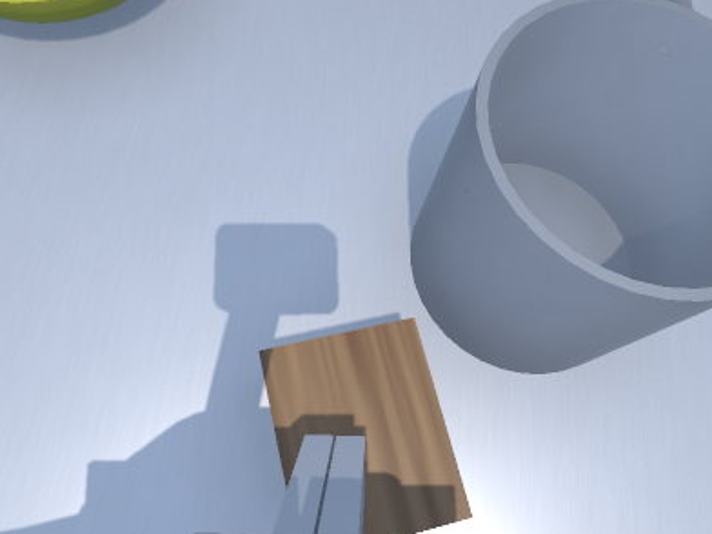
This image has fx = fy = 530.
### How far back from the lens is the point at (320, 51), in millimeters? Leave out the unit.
240

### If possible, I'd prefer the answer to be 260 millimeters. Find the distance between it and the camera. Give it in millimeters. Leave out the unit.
240

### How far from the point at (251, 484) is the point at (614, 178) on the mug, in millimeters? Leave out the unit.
173

